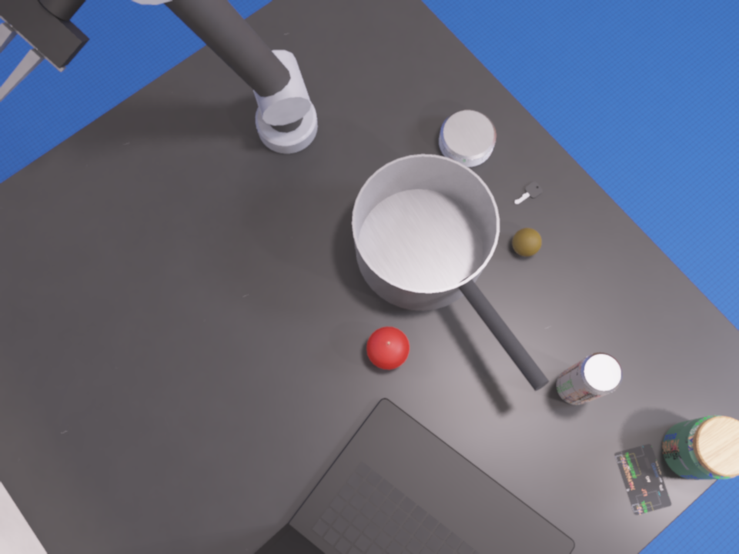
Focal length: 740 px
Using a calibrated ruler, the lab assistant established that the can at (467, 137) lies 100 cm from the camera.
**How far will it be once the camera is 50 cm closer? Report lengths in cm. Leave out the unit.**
50

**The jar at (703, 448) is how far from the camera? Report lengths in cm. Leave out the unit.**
82.2

